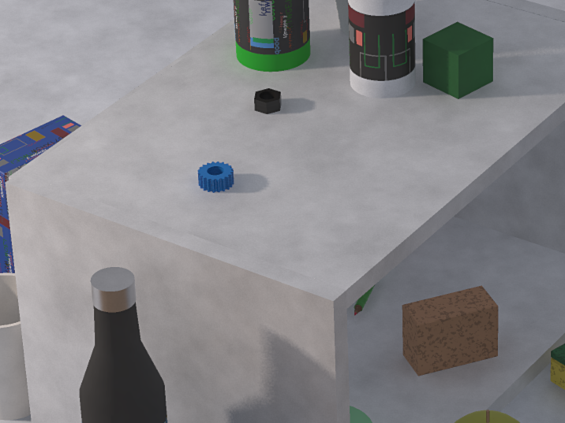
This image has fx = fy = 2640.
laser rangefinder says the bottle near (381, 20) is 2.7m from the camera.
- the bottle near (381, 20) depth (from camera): 2.7m
